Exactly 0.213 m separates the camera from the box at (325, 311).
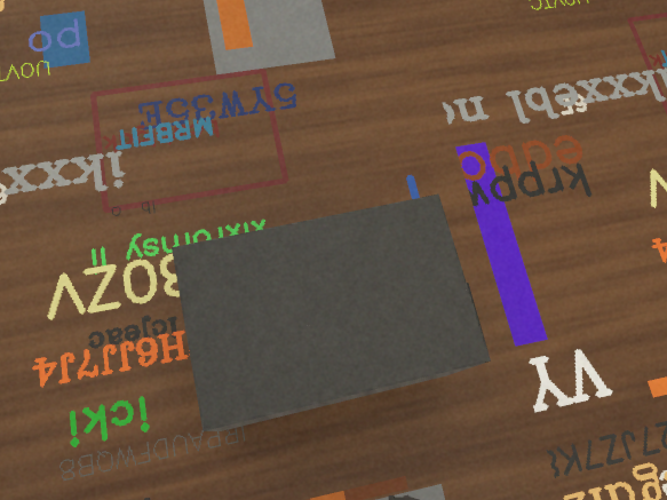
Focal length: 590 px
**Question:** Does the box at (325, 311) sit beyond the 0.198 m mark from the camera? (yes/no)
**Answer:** yes

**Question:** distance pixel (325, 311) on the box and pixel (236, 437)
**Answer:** around 0.084 m

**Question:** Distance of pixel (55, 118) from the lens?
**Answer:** around 0.295 m

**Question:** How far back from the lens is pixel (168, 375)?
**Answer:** around 0.263 m

